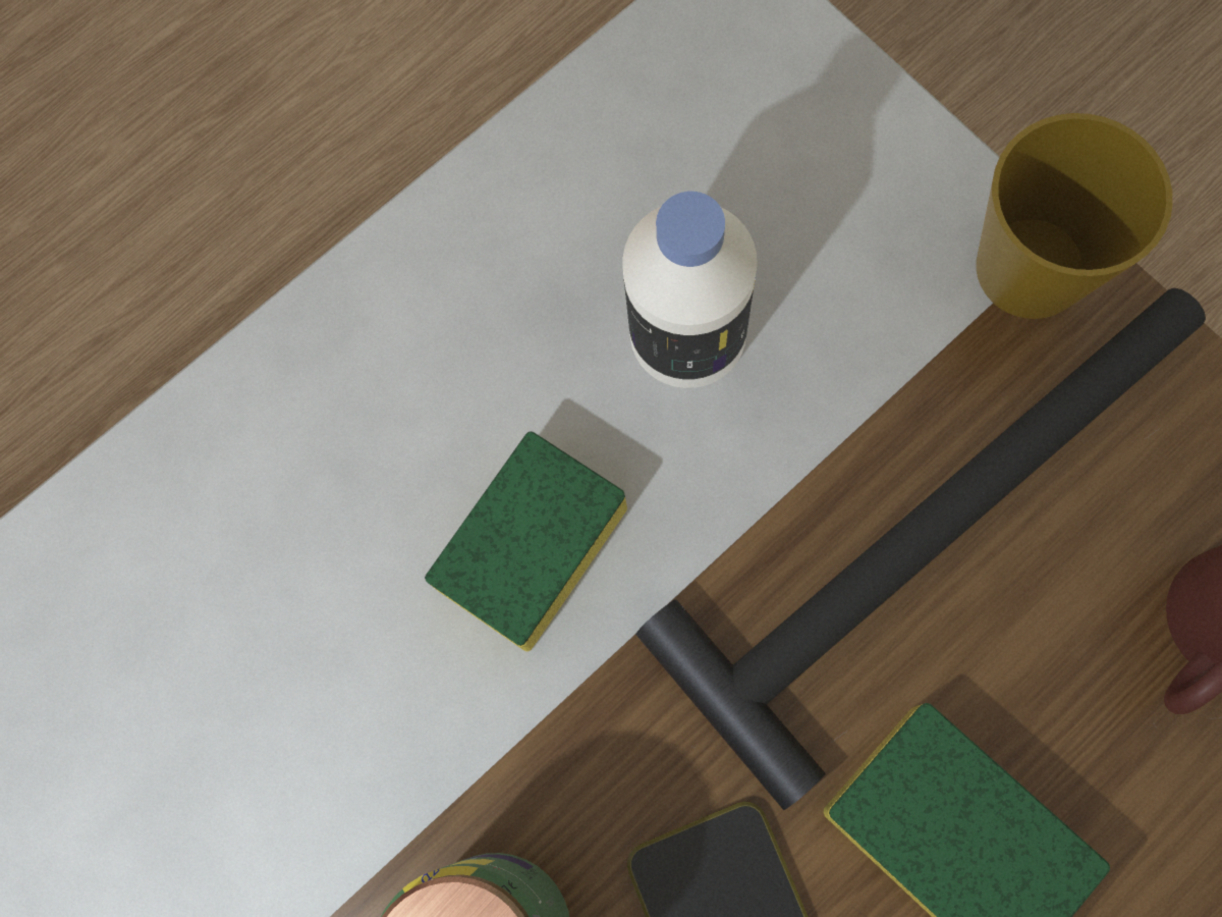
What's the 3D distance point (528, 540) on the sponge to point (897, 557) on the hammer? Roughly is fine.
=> 18 centimeters.
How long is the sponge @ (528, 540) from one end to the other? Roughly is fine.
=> 9 centimeters.
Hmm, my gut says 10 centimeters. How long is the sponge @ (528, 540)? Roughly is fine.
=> 9 centimeters.
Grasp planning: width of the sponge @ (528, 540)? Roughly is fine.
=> 6 centimeters.
